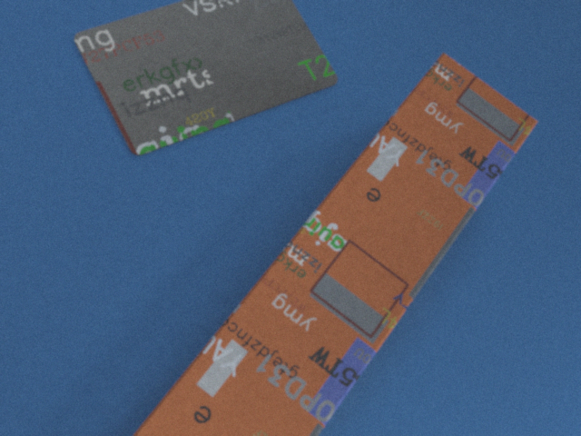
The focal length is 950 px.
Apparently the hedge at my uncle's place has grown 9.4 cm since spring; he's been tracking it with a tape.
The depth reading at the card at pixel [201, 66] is 35 cm.
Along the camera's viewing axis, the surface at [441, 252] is 29 cm out.
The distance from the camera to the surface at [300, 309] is 28 cm.
